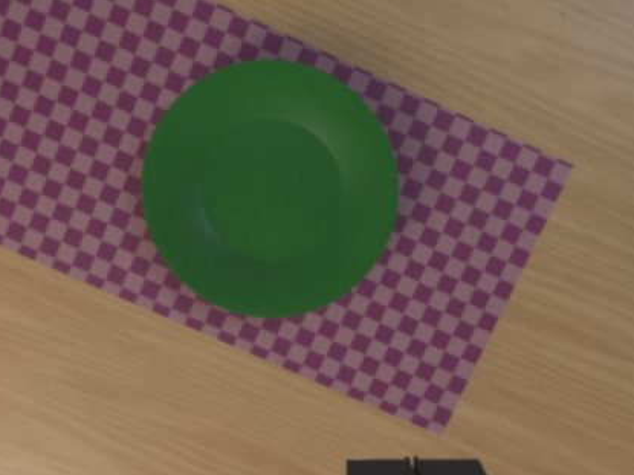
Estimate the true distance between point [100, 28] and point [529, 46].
About 29.7 centimeters.
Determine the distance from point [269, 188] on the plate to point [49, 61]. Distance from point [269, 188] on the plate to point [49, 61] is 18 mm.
It looks closer to 17.6 centimeters, so I'd double-check that 18 mm.
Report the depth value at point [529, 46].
About 38.8 centimeters.
